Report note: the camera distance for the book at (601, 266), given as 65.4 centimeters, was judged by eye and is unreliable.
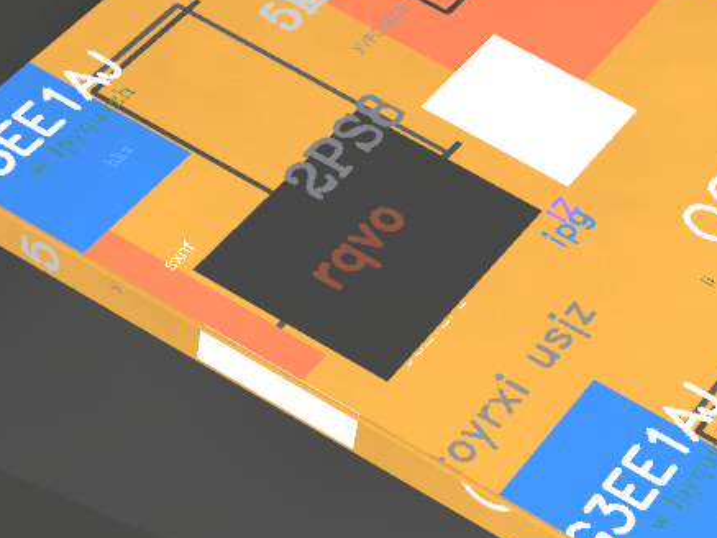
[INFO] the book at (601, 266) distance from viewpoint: 55.2 centimeters
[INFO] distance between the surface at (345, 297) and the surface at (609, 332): 5.4 centimeters
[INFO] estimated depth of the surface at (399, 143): 56.9 centimeters
